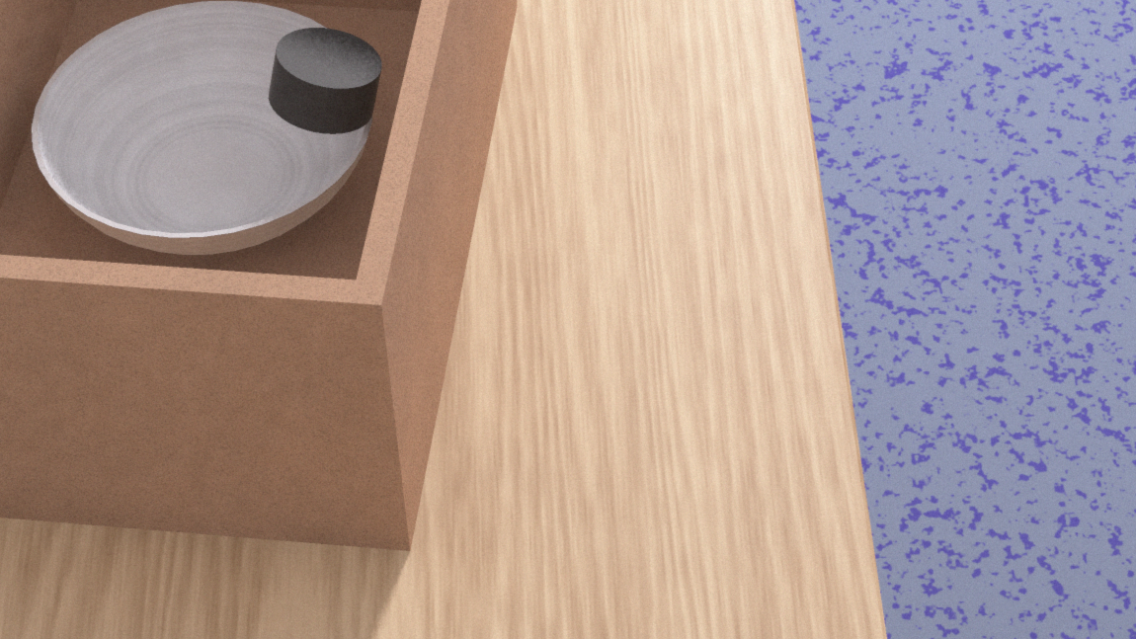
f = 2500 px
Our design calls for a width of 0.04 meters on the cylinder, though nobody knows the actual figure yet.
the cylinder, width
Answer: approximately 0.05 meters
